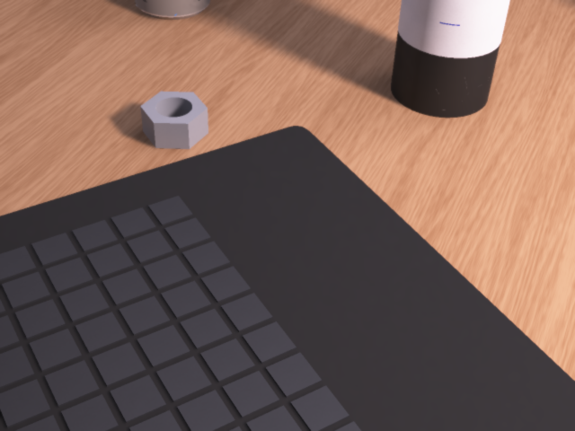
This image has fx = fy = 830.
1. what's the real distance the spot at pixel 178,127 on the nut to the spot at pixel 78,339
My estimate is 15.2 centimeters.
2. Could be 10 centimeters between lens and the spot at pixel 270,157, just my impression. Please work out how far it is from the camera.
The depth is 43.3 centimeters.
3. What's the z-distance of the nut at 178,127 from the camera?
It's 44.7 centimeters away.
